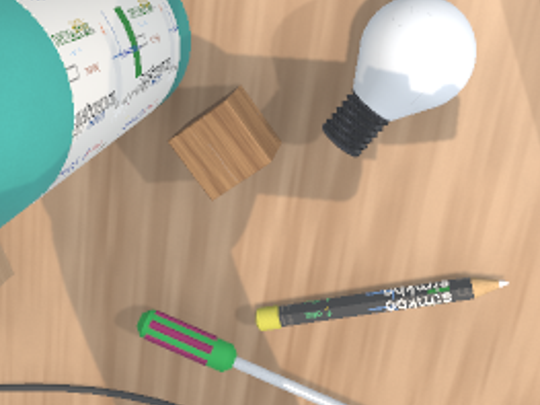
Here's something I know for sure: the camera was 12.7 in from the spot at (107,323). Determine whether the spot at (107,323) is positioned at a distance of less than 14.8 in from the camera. yes
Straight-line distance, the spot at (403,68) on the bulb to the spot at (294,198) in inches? ~3 in
